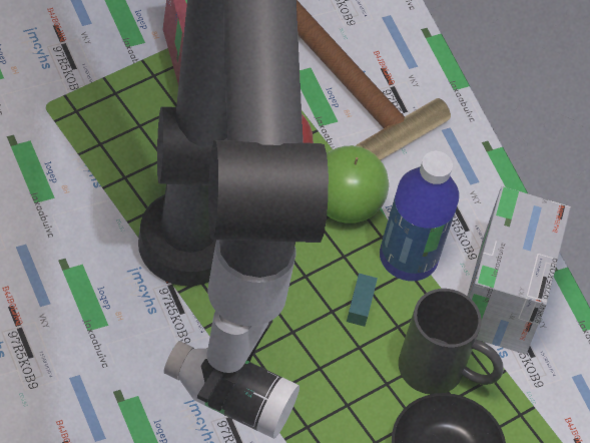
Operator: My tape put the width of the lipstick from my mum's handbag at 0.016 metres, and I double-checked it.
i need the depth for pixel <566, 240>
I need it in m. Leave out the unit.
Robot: 3.4
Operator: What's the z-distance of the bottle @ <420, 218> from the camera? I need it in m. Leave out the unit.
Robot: 2.3
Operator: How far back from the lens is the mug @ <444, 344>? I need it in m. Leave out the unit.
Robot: 2.3
